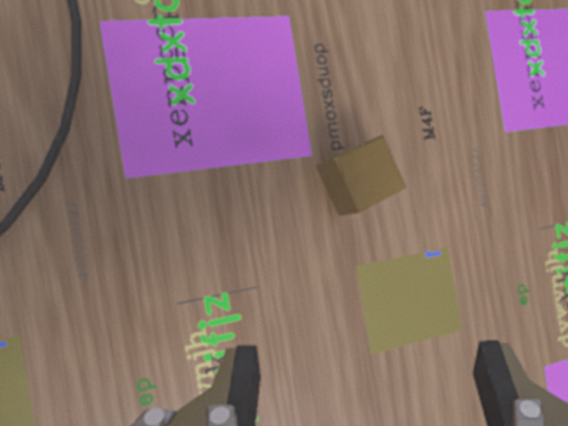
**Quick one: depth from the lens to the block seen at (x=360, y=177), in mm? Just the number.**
227

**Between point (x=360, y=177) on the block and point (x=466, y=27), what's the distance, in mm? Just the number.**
111

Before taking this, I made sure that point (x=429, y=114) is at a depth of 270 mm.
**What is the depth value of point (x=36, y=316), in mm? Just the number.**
217

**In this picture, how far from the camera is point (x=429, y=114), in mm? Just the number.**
270

